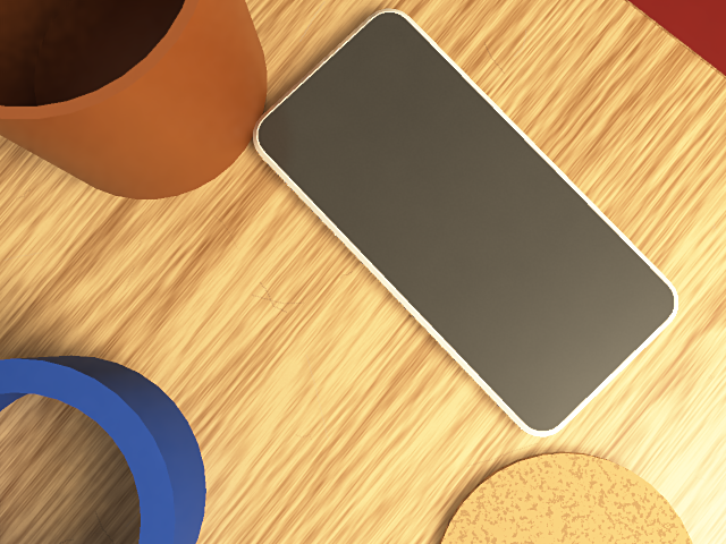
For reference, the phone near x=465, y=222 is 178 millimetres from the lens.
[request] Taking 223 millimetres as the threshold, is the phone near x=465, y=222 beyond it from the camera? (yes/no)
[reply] No
